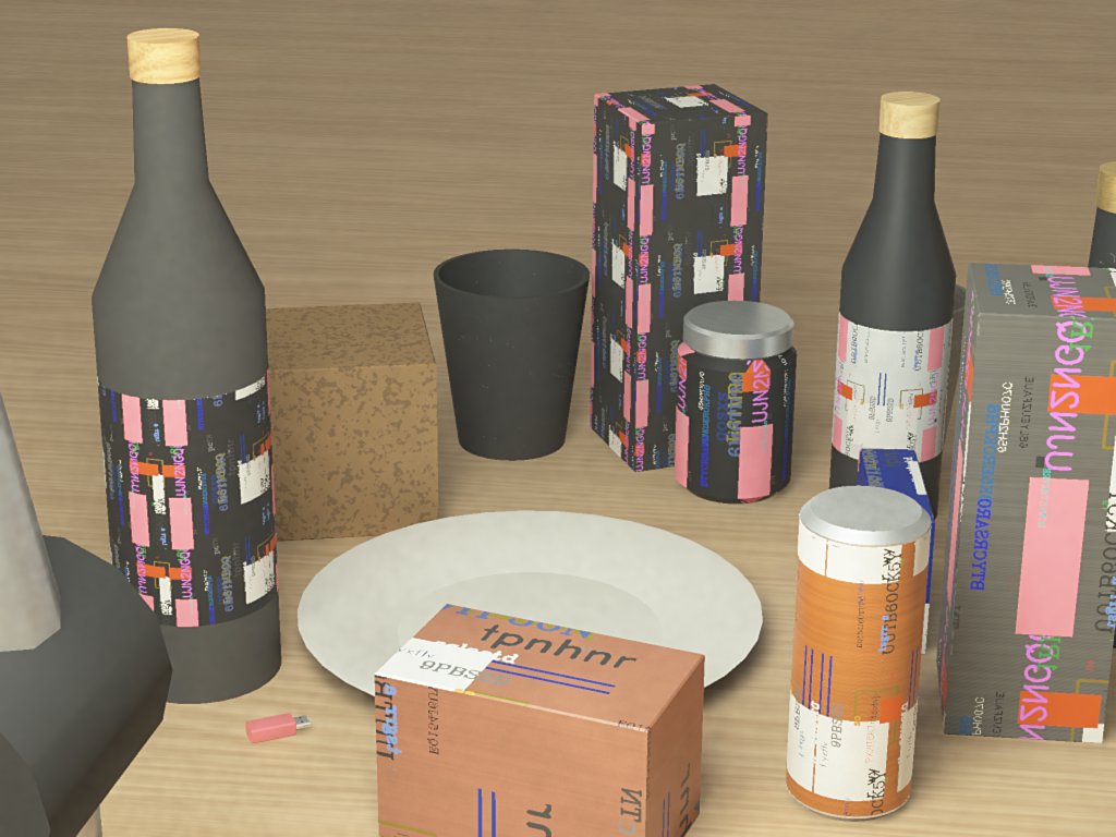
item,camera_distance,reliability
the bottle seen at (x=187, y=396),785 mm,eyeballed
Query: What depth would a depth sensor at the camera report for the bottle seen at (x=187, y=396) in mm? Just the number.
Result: 963
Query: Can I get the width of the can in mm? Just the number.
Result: 52
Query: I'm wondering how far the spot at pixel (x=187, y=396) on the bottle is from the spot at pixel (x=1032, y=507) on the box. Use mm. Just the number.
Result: 367
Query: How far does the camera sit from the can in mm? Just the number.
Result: 896
